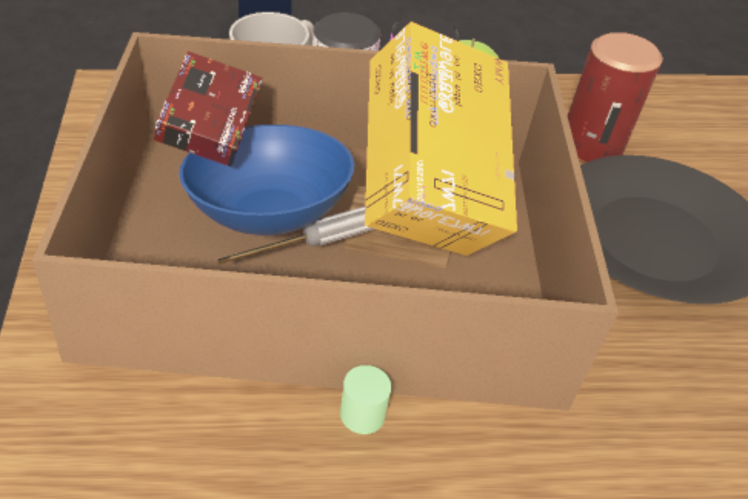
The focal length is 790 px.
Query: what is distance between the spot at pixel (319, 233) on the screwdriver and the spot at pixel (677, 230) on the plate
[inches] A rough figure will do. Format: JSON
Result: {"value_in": 14}
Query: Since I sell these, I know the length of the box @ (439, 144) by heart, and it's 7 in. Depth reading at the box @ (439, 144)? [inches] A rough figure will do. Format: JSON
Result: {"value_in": 24}
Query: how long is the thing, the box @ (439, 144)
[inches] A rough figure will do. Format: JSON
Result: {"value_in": 7}
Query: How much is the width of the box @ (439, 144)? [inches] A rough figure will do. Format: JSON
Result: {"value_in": 5}
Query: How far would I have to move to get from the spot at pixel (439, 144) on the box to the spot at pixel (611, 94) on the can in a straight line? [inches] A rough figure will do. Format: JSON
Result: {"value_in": 12}
